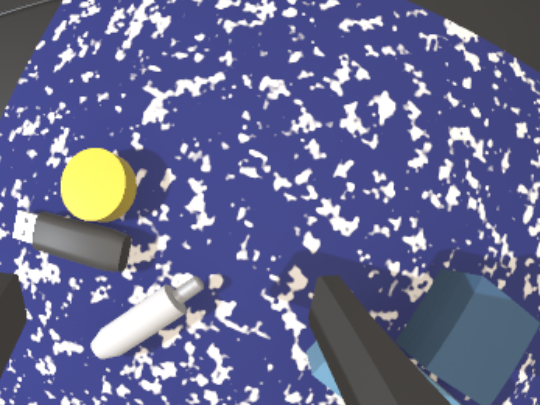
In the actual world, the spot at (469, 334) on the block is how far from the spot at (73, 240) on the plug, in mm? 136mm
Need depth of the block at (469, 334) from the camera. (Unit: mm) 100mm
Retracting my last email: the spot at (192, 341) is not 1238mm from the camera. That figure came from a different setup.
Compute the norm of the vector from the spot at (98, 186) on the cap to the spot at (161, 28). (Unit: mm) 71mm
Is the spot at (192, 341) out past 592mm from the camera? No
